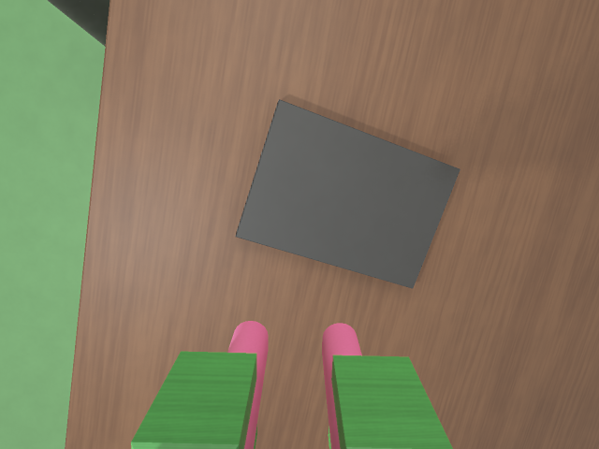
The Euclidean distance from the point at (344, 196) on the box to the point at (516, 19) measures 10.5 inches.
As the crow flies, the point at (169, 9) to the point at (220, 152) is 5.3 inches.
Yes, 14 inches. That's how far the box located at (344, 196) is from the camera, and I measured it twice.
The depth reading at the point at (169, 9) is 12.5 inches.
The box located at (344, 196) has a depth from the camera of 14 inches.
